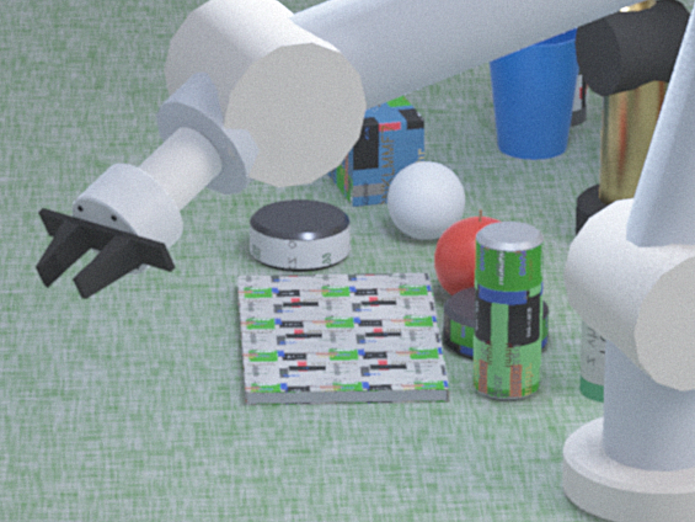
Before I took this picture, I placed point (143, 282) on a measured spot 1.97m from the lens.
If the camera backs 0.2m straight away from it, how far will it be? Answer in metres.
2.17m
